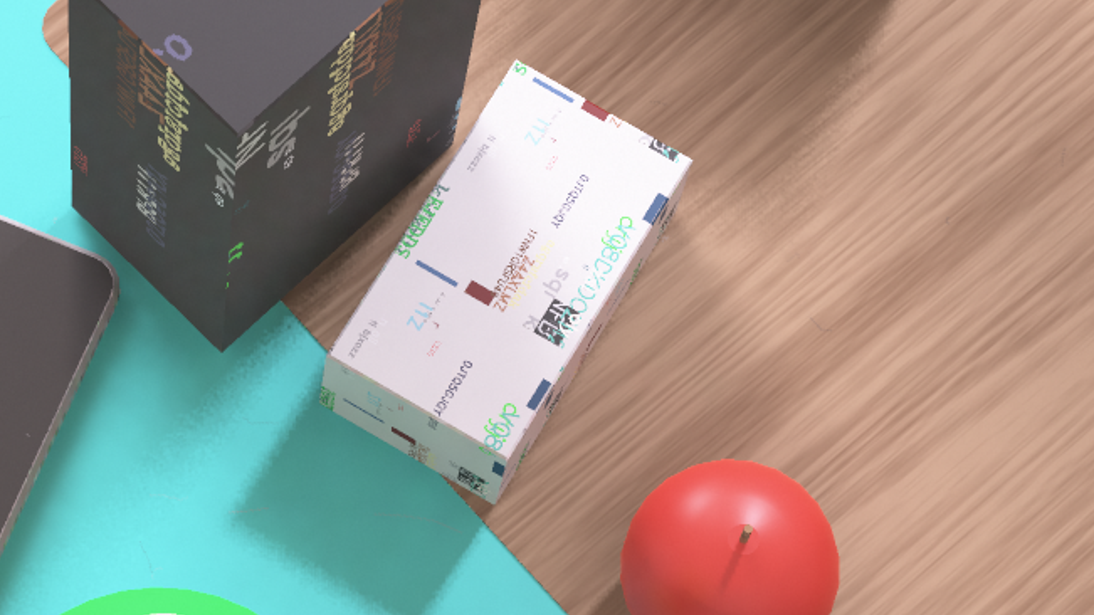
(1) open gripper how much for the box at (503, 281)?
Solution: 0.06 m
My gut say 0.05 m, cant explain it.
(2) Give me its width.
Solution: 0.06 m
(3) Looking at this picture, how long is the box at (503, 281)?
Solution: 0.12 m
